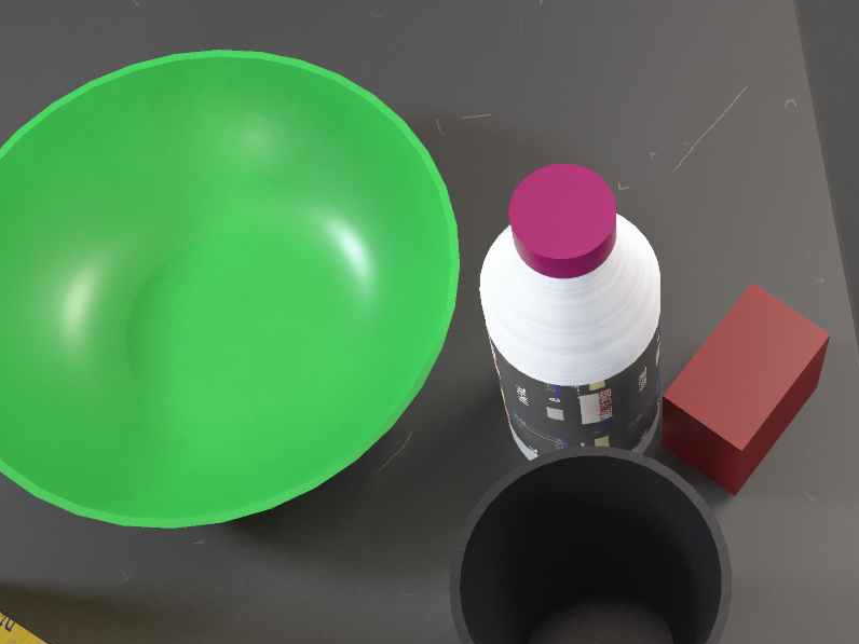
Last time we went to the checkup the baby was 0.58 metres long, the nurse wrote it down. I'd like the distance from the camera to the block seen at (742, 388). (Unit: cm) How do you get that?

Real span ≈ 6.8 cm
Edges: (686, 462), (798, 313)
Span in pixels = sqrt((798 - 686)^2 + (462 - 313)^2) = 186 px
Focal length ≈ 1640 px
Depth = focal length * real span / span in pixels = 1640 * 6.8 / 186 = 60.0 cm
